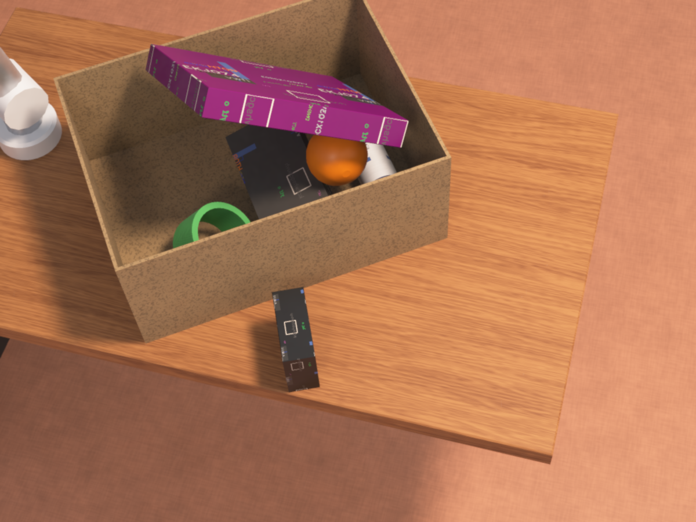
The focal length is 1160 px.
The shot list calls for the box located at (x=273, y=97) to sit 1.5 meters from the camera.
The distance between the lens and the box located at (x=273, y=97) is 1.26 meters.
